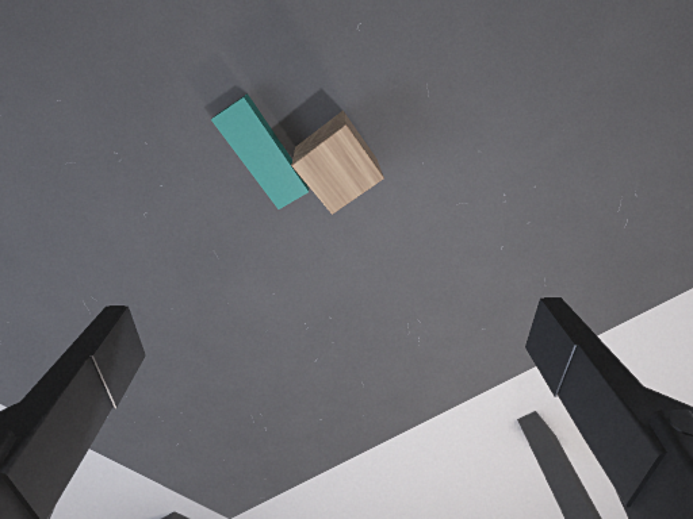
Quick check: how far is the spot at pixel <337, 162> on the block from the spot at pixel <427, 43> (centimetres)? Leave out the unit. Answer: 9.8
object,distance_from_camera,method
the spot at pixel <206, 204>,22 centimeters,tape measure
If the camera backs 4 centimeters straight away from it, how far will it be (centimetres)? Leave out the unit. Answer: 26
